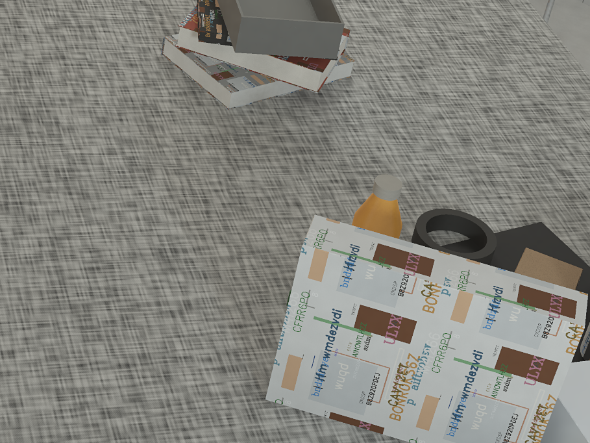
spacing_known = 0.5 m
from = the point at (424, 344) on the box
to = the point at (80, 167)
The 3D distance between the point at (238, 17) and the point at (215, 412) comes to 0.56 m.
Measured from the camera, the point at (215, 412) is 1.36 m away.
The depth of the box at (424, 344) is 1.31 m.
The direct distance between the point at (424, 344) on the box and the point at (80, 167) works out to 0.5 m.
